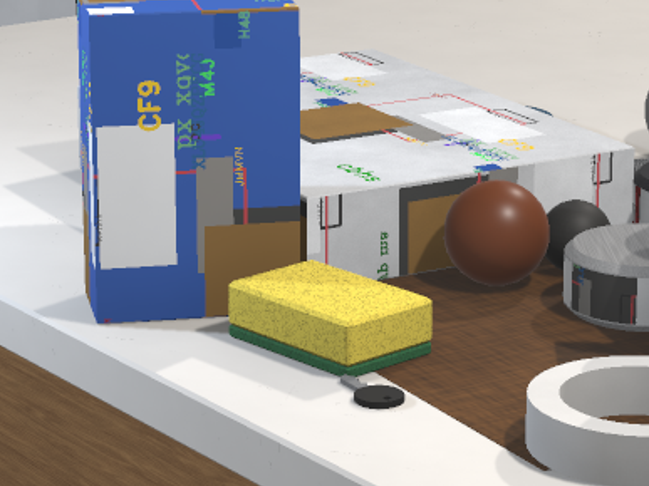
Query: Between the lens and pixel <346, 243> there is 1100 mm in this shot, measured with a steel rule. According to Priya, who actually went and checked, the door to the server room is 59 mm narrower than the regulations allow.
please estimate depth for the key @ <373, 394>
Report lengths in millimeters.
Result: 972 mm
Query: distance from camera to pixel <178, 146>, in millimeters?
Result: 1042 mm
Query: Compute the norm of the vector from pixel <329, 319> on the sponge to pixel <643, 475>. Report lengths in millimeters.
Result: 159 mm
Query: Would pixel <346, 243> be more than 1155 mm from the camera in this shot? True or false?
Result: False
